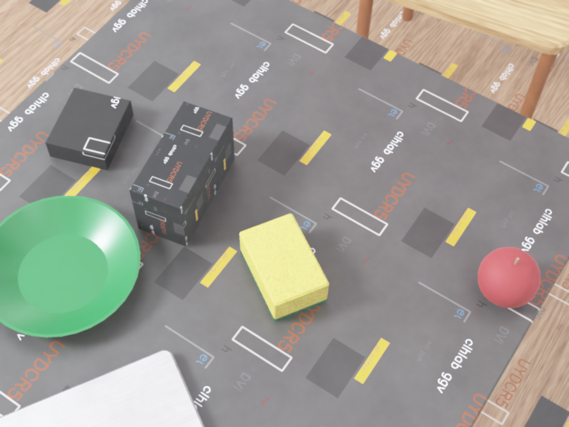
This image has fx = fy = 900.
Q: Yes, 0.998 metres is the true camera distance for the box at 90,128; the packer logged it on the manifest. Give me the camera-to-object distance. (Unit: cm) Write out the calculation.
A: Distance from the camera = 99.8 cm, as given
No estimate is needed, so the answer is 99.8 cm.
